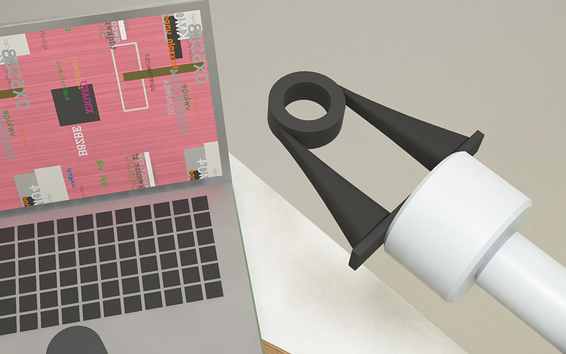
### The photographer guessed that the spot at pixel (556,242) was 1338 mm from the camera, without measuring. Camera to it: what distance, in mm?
1674 mm

